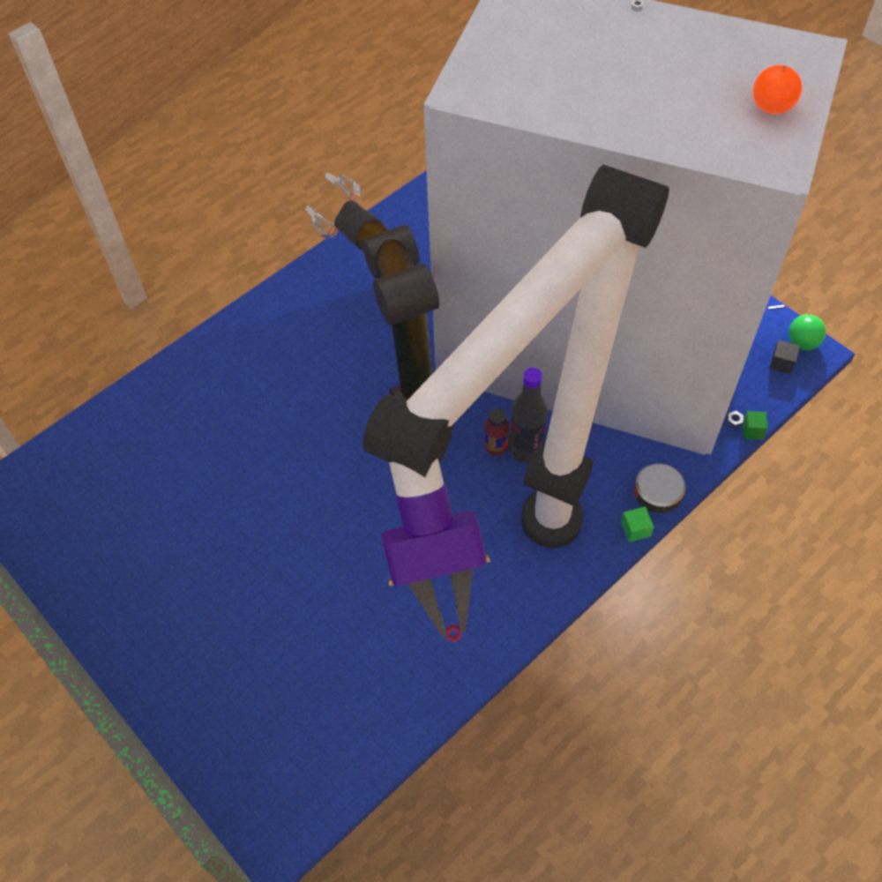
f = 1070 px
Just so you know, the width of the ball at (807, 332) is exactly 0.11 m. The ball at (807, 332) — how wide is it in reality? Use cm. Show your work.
Physical span: about 11.0 cm, as given
So the width is 11.0 cm.
